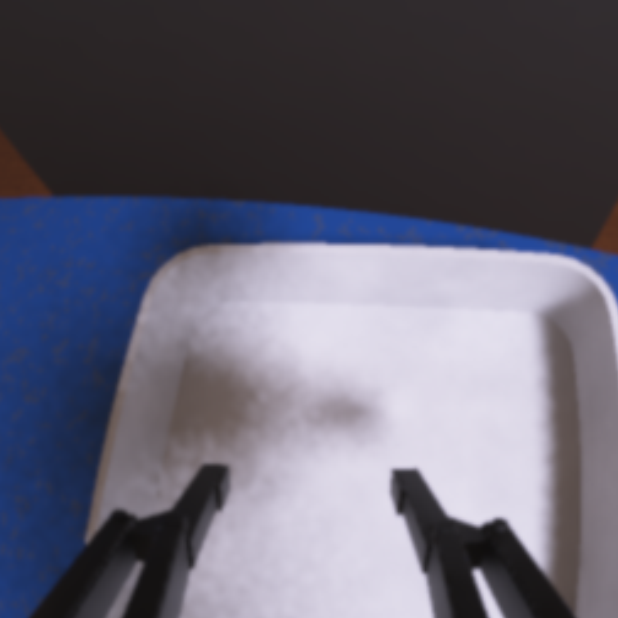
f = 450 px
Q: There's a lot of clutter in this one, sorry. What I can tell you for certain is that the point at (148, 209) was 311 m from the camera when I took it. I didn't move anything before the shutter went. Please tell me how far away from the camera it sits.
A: It looks closer to 311 millimetres, so I'd double-check that 311 m.
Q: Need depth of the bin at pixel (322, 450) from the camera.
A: 207 millimetres
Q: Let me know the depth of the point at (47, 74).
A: 599 millimetres
